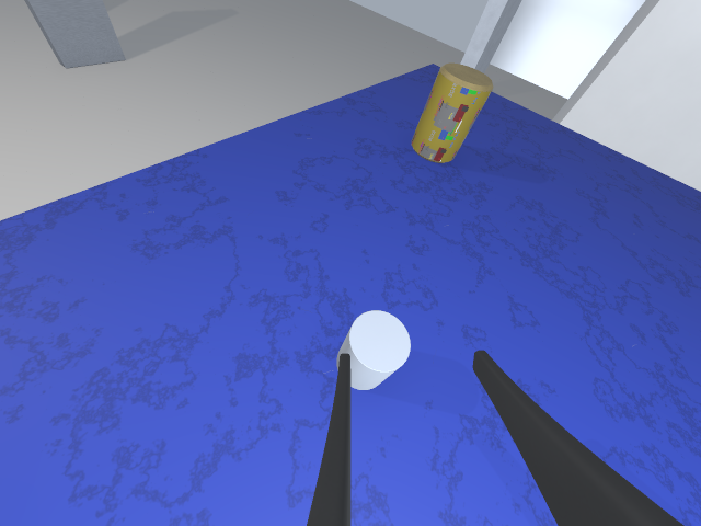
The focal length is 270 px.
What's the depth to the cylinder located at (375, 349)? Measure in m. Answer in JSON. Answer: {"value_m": 0.171}
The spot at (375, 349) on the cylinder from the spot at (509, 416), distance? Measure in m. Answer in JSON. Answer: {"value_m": 0.081}
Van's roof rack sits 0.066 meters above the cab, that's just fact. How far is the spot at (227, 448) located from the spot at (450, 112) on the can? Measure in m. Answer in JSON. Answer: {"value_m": 0.424}
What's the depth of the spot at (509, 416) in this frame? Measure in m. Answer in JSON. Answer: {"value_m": 0.103}
